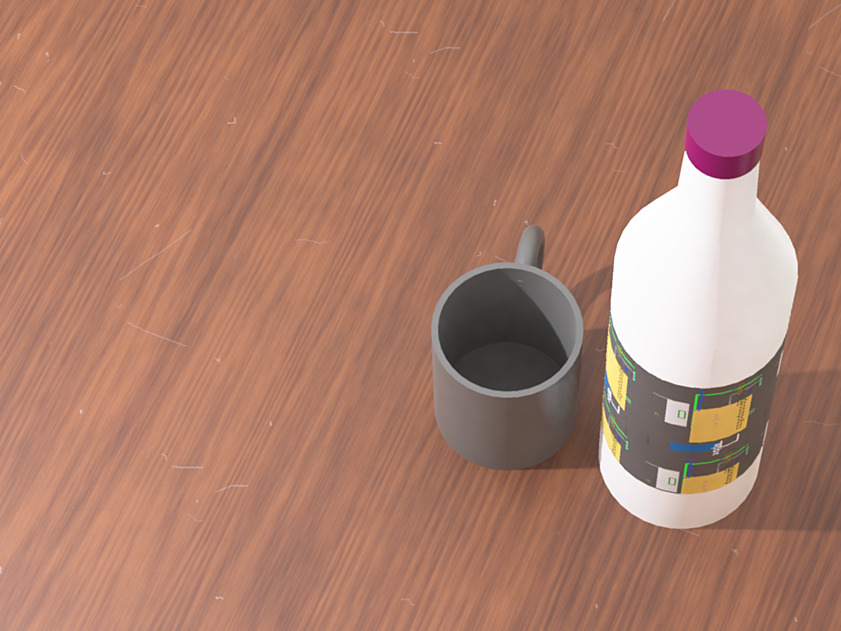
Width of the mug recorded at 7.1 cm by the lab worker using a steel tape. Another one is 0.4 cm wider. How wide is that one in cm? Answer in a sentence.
That comes to 7.5 cm.
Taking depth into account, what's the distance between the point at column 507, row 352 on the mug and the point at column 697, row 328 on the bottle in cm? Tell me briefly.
Straight line: 23.5 cm.
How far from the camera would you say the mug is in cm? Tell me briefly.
142.1 cm from the camera.
